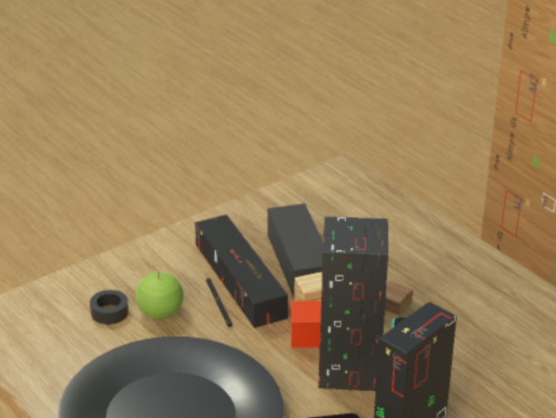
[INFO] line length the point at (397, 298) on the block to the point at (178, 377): 0.31 m
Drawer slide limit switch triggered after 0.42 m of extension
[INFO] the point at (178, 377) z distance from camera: 1.7 m
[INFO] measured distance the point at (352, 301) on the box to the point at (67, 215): 1.93 m
